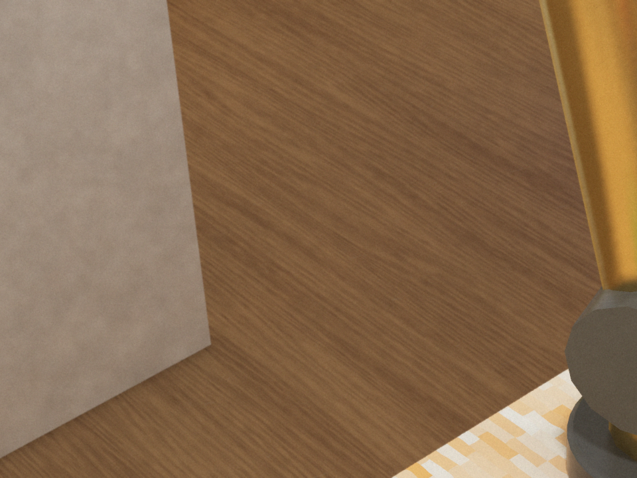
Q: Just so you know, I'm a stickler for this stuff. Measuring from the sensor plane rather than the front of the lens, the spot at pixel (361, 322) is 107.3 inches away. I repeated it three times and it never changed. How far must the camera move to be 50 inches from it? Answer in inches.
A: 57.3 inches
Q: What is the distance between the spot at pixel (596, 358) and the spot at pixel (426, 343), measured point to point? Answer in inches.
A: 61.9 inches
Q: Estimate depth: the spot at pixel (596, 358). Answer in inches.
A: 43.5 inches
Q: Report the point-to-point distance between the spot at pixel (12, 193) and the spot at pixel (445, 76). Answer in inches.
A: 44.2 inches
